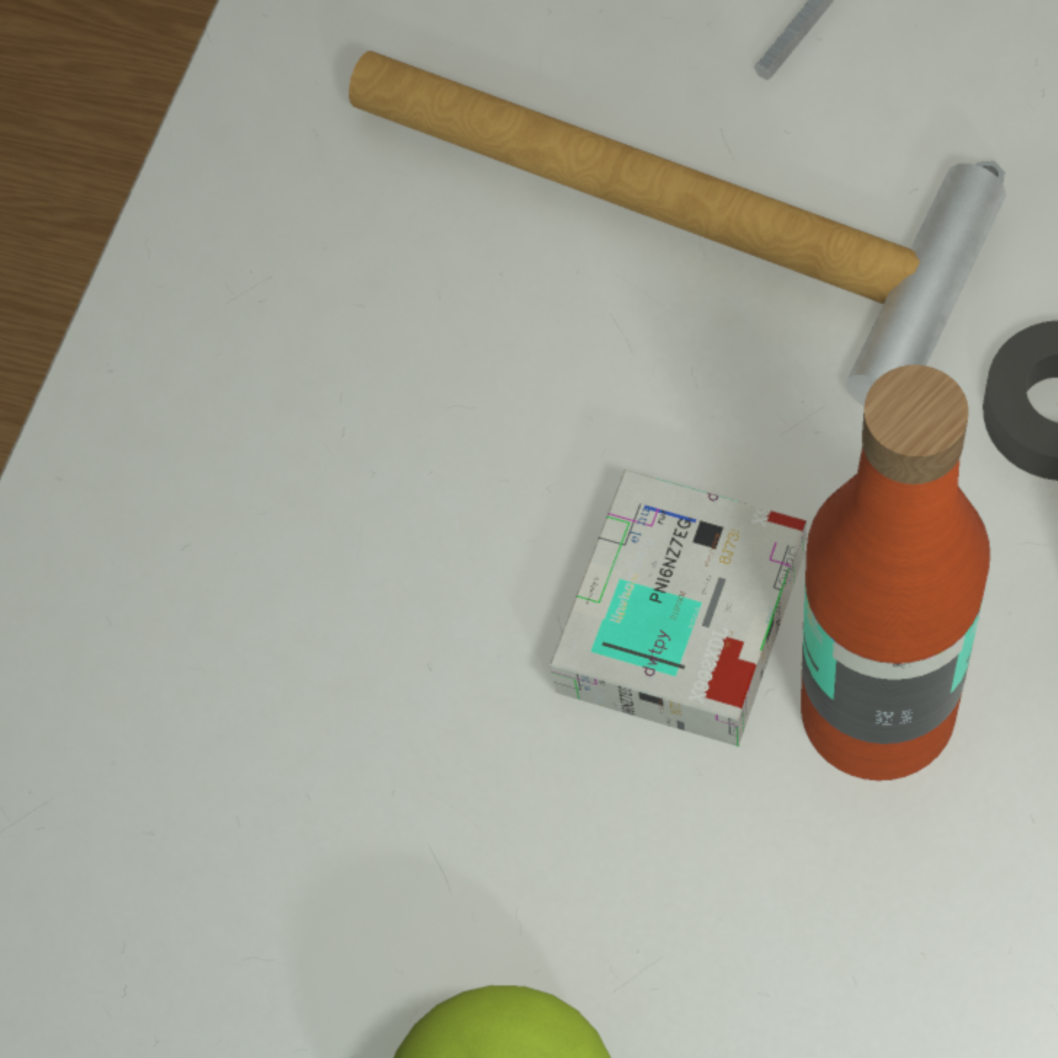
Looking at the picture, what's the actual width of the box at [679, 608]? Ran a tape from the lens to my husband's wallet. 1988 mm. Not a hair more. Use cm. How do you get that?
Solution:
Distance ≈ 81.9 cm
Endpoints: (584, 574), (775, 637)
Size in pixels = √((775 - 584)² + (637 - 574)²) = 201 px
Focal length ≈ 2180 px
Physical size = distance · size in pixels / focal length = 81.9 · 201 / 2180 = 7.6 cm
